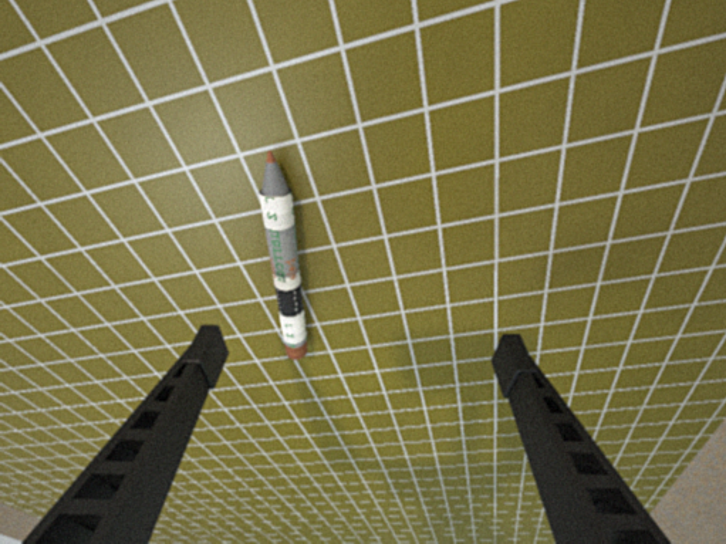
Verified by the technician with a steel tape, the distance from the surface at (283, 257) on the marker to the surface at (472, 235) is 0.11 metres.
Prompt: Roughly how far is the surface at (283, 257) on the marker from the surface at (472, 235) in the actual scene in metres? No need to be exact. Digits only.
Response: 0.11

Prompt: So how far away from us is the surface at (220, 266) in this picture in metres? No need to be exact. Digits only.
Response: 0.21

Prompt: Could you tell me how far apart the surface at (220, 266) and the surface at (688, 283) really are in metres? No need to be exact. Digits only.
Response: 0.3

